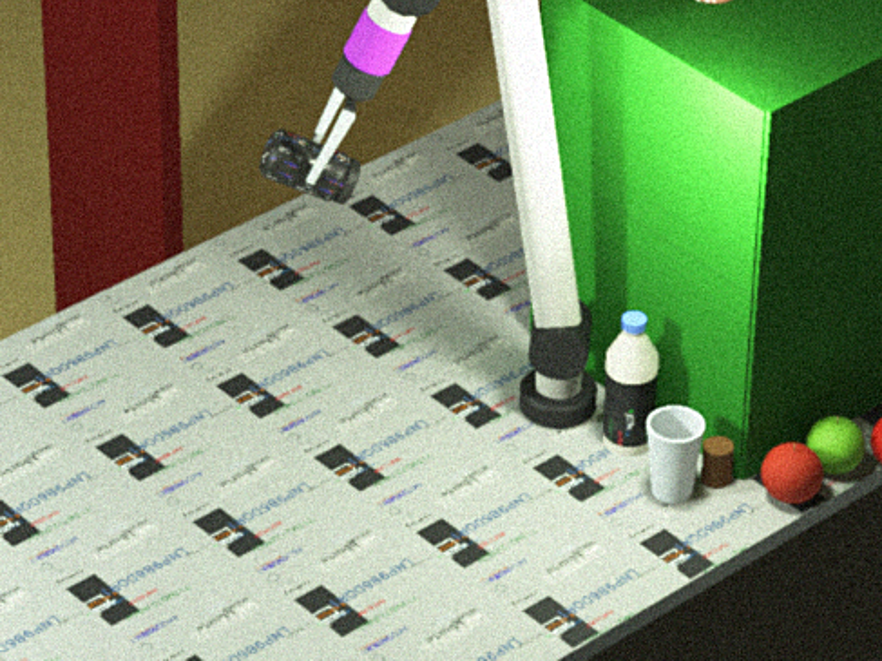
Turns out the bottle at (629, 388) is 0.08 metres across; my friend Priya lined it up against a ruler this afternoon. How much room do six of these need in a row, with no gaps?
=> 0.48 metres
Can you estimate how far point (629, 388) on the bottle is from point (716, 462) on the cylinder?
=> 0.18 metres
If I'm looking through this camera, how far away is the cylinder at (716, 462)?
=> 6.68 metres
